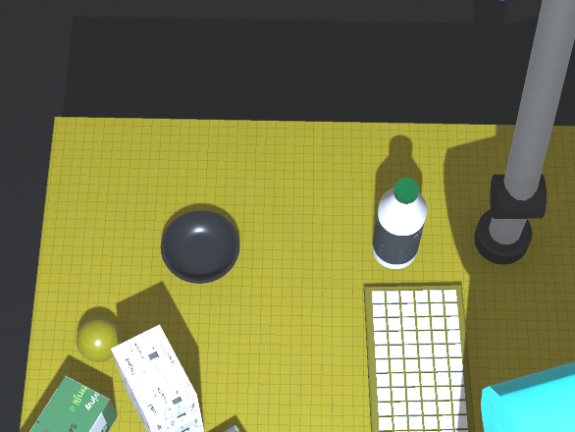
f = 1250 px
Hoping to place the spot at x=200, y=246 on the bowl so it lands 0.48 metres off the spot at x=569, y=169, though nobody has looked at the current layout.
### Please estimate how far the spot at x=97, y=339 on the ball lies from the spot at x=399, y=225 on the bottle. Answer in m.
0.41 metres

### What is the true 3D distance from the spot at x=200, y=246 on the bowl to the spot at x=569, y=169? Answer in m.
0.52 metres

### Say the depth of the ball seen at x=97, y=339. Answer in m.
1.58 metres

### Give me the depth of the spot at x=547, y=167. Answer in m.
1.75 metres

